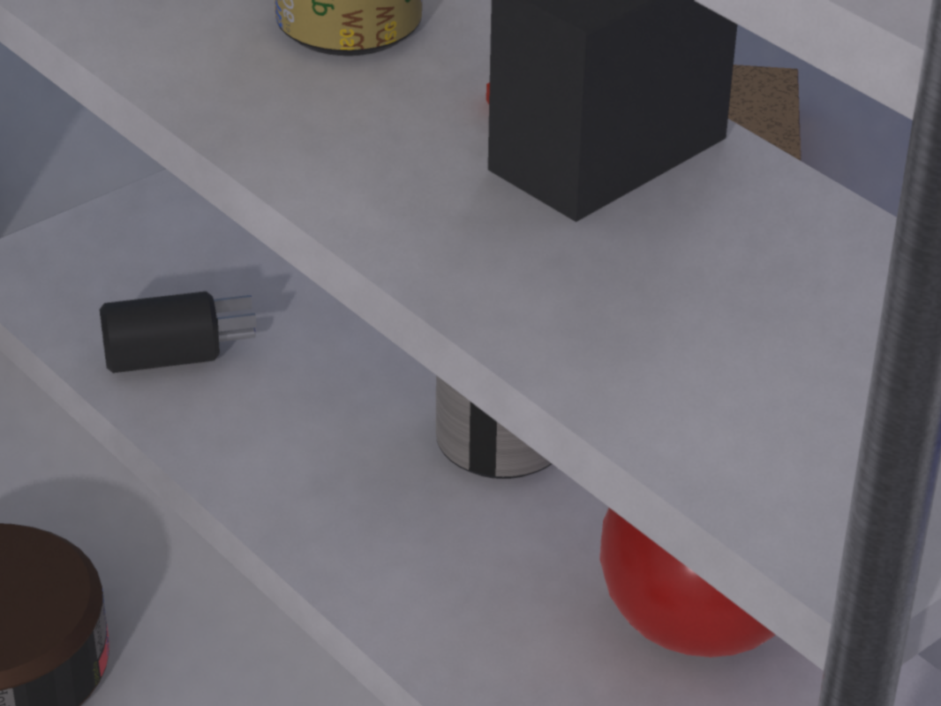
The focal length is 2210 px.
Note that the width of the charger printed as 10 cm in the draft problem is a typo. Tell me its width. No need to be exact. ~3 cm
